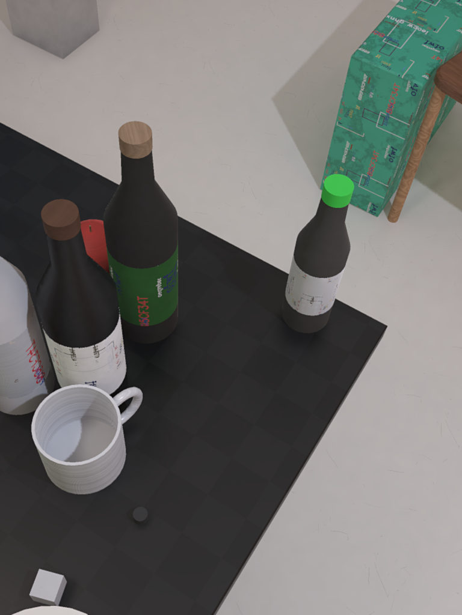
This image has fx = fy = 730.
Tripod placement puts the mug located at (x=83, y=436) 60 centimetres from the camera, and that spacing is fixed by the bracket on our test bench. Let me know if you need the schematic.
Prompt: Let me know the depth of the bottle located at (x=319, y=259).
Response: 58.5 centimetres

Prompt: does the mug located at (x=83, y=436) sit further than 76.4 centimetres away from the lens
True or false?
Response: false

